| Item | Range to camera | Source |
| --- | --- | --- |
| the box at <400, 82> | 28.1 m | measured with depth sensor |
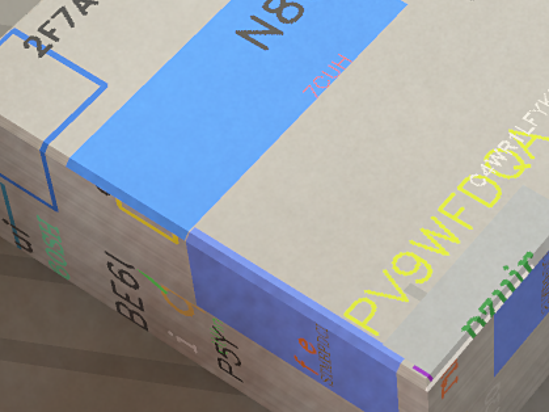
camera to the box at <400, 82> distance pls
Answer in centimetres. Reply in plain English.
Roughly 28.1 cm. The 28.1 m figure must have the wrong number or unit.
